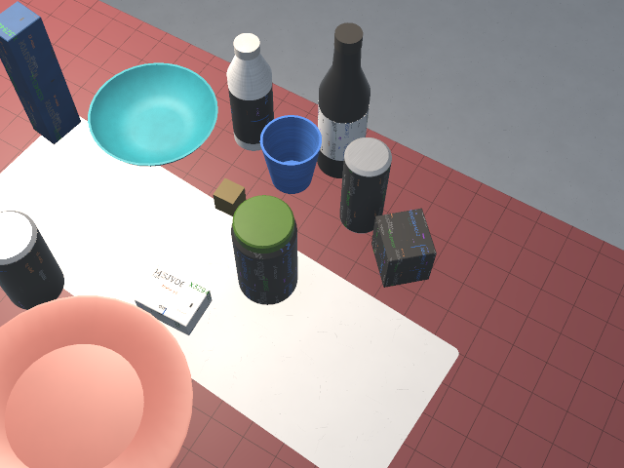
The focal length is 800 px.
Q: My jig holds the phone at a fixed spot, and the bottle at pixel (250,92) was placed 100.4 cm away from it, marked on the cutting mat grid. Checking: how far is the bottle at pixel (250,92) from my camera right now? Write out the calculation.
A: Depth = 100.4 cm (from the question)
There's nothing to calculate: the depth is 100.4 cm.
